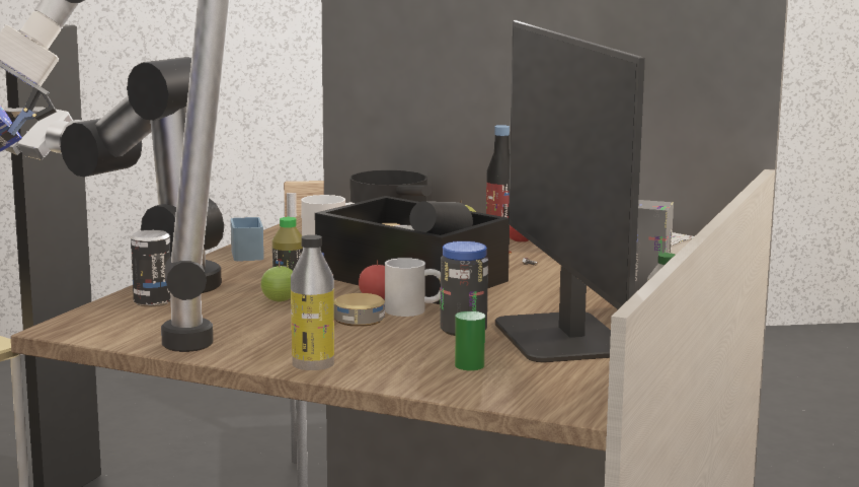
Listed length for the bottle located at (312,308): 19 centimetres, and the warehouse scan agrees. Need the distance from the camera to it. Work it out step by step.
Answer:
Physical span = 19.0 cm, as given
Endpoints: (312, 234), (312, 369)
Span in pixels = 369 - 234 = 135 px
Focal length ≈ 1370 px
Distance from the camera = focal length · physical span / span in pixels = 1370 · 19.0 / 135 = 192.8 cm
